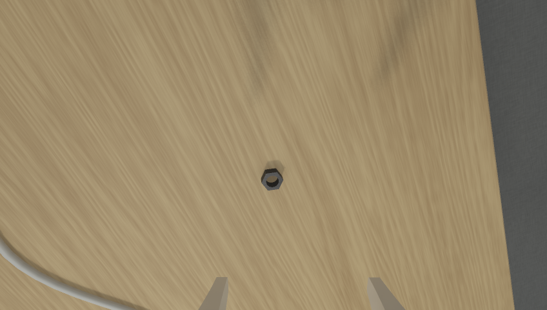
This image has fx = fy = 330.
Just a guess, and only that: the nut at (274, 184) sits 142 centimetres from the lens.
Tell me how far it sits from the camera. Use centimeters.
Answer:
22.9 centimetres.
